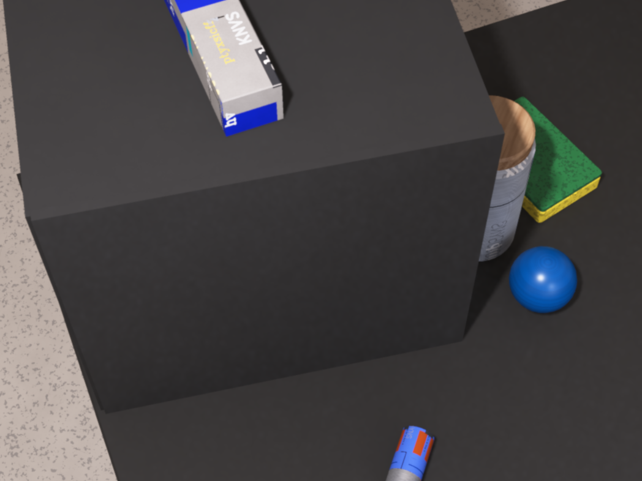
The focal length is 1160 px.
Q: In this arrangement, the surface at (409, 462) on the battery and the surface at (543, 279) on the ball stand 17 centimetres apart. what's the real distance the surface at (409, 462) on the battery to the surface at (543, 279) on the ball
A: 17 centimetres.
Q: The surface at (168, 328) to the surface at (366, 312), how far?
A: 13.9 centimetres.
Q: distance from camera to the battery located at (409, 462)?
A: 80.2 centimetres.
